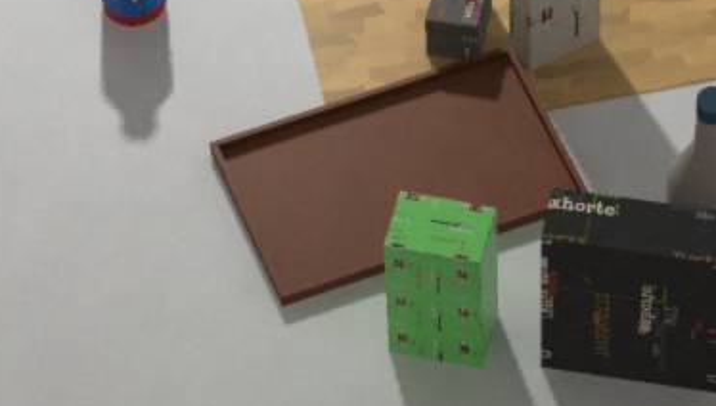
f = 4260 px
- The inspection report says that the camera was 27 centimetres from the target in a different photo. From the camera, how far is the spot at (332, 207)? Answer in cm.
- 400 centimetres
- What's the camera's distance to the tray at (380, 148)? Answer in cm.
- 403 centimetres
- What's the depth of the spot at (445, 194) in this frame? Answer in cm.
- 400 centimetres
